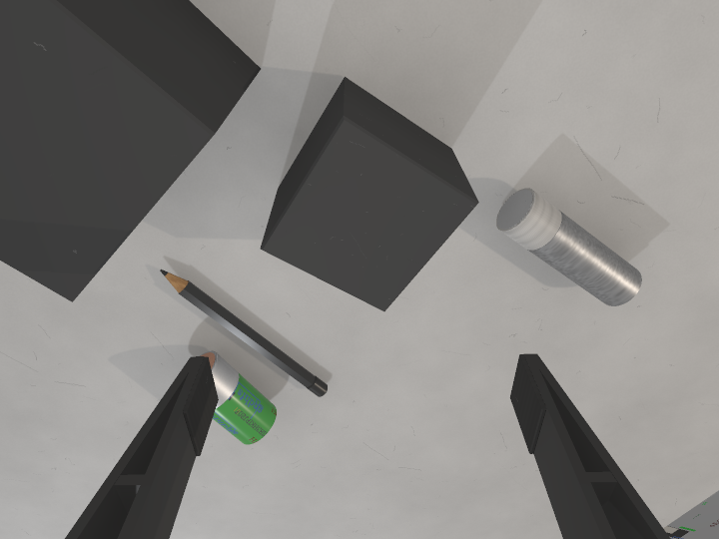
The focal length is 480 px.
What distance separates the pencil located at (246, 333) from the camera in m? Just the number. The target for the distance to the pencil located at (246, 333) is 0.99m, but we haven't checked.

0.241

